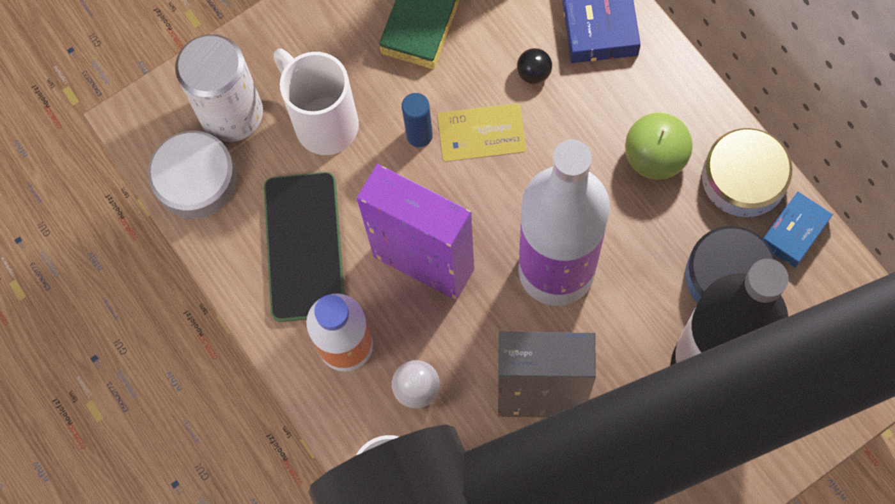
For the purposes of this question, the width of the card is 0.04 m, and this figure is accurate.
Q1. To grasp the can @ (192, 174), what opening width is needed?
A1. about 0.06 m

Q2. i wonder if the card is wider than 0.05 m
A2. no

